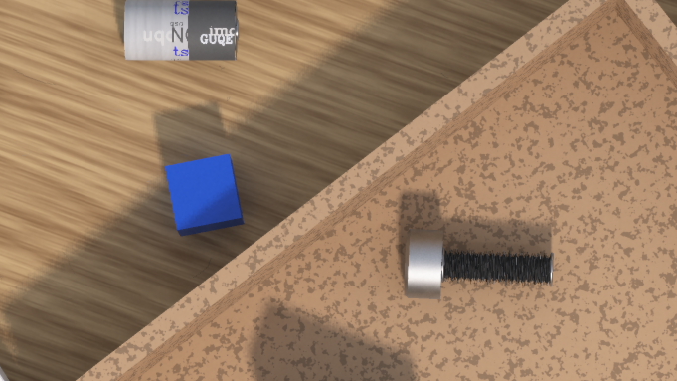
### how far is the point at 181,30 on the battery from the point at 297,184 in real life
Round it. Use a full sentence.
The distance from the point at 181,30 on the battery to the point at 297,184 is 0.1 metres.

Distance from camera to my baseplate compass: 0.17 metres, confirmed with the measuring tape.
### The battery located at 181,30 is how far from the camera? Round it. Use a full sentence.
In camera coordinates, the battery located at 181,30 has a depth of 2.9 metres.

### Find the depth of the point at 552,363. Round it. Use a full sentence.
The depth of the point at 552,363 is 2.9 metres.

